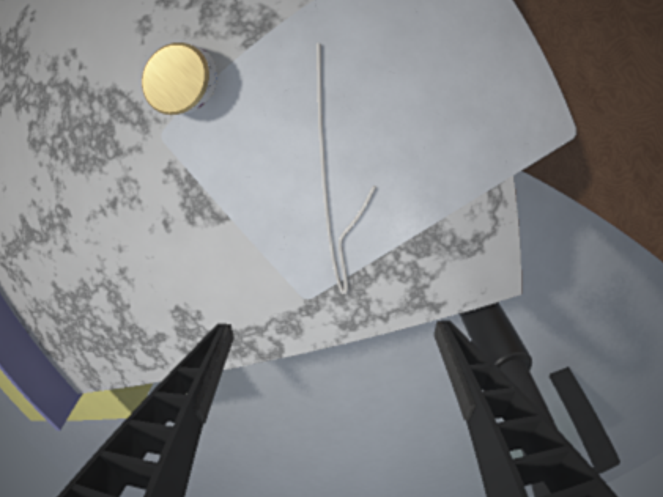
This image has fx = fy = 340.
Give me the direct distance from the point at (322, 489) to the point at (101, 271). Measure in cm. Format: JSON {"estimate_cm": 249.1}
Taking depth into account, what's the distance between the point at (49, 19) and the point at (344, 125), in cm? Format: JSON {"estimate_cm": 46.2}
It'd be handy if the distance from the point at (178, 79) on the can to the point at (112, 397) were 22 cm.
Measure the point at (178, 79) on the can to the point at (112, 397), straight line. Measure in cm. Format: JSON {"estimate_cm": 99.3}
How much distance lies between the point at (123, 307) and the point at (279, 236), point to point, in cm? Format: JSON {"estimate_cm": 31}
